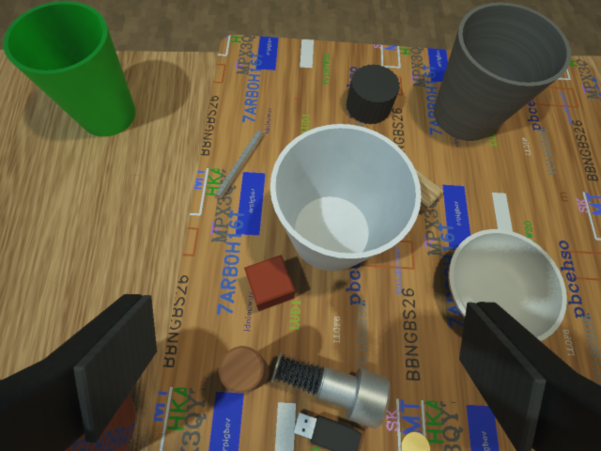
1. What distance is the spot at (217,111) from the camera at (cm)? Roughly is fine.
33
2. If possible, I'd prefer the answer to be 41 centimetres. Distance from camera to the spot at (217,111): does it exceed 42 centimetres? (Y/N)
N.
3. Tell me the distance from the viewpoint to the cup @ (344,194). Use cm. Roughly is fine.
30
